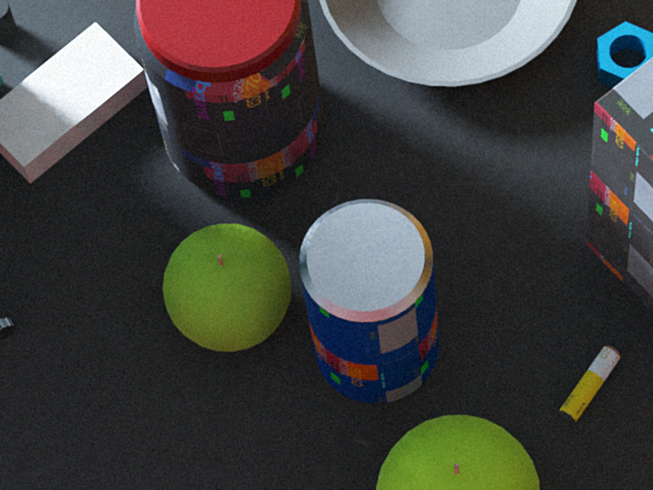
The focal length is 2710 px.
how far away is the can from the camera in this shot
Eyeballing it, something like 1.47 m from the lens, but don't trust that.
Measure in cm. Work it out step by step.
Real size ≈ 6.4 cm
Edge pixels: (306, 305), (435, 297)
Size in pixels = √((435 − 306)² + (305 − 297)²) = 129 px
Distance from the camera = focal length × real size ÷ size in pixels = 2710 × 6.4 ÷ 129 = 134.4 cm
